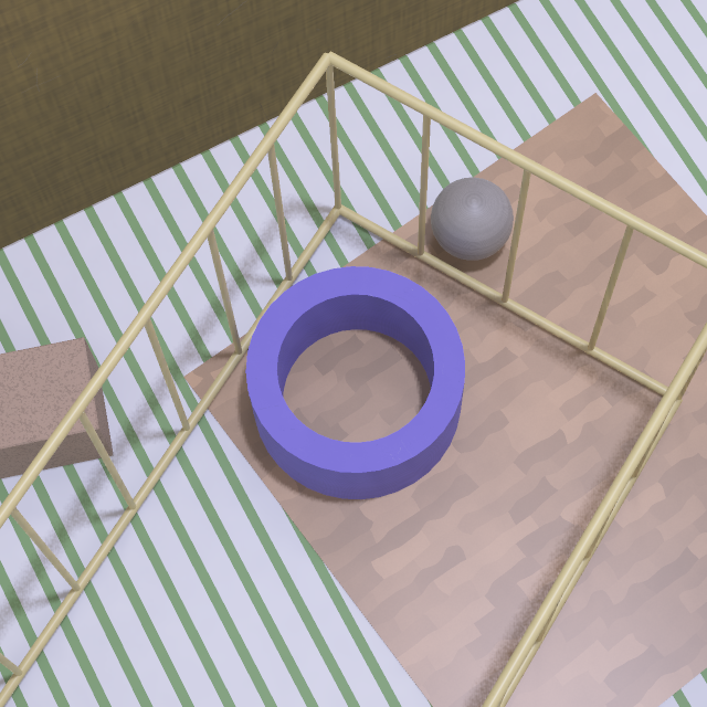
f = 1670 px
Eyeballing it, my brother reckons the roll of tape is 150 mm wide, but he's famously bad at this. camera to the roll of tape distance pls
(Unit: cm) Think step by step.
Real span ≈ 10.4 cm
Edges: (248, 382), (463, 382)
Span in pixels = 463 − 248 = 215 px
Depth = focal length × real span ÷ span in pixels = 1670 × 10.4 ÷ 215 = 80.8 cm
